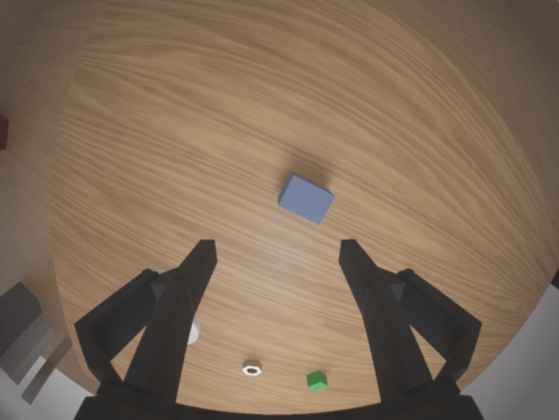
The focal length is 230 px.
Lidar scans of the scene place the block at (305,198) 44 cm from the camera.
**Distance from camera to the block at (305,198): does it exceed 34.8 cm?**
yes

